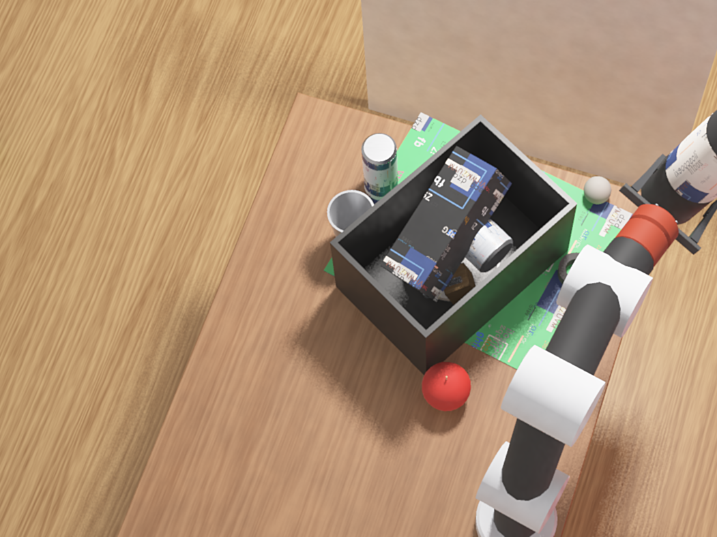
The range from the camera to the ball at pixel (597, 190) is 8.4 ft.
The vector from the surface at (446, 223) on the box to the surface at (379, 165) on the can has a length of 0.6 ft.
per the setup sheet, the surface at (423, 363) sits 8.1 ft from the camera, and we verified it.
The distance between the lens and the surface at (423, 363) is 8.1 ft.
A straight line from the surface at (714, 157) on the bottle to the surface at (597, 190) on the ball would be 1.3 ft long.
